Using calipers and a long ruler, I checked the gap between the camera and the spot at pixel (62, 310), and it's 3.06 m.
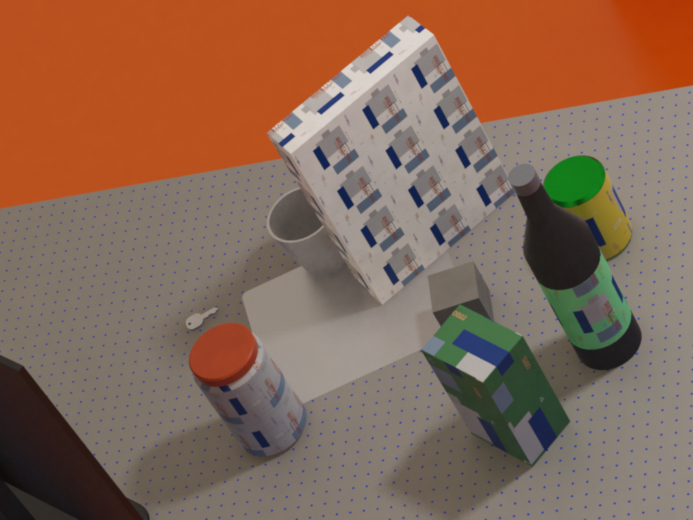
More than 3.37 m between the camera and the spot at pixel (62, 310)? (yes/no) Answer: No
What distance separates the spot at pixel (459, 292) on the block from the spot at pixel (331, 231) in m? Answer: ~0.14 m
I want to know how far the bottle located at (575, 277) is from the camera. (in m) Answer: ~2.63 m
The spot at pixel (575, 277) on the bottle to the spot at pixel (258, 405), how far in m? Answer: ~0.35 m
